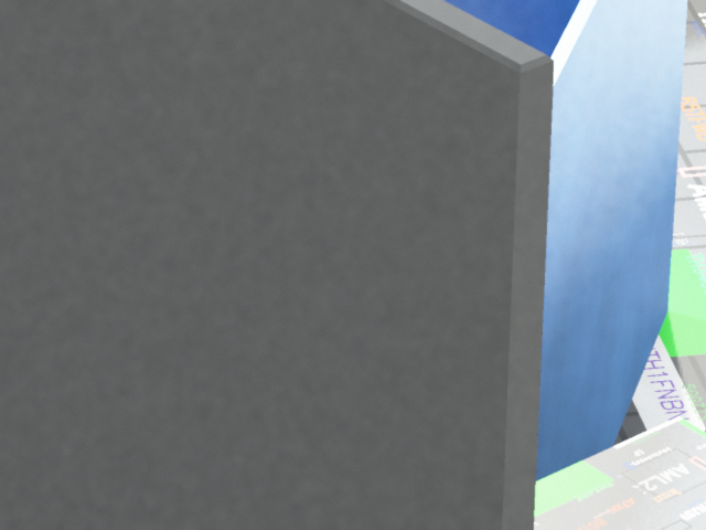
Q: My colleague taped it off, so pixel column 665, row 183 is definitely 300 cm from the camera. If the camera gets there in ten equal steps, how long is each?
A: 30 cm
